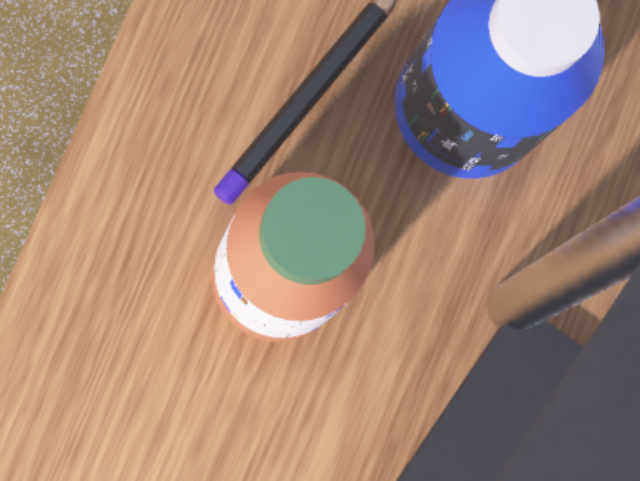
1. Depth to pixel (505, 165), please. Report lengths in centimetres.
72.9
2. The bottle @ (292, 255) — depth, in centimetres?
62.5
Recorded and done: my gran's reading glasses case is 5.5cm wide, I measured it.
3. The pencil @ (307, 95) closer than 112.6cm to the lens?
yes
